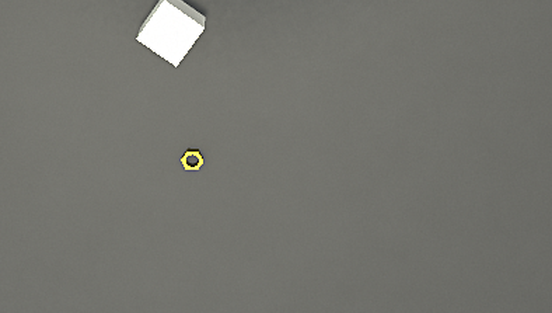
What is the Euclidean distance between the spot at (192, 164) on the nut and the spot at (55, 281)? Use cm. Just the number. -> 10.2
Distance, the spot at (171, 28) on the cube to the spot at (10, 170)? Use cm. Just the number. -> 12
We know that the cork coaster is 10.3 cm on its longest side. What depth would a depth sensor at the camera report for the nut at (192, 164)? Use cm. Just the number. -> 45.4
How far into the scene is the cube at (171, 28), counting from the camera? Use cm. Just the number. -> 40.6
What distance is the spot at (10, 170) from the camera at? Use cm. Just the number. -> 45.1
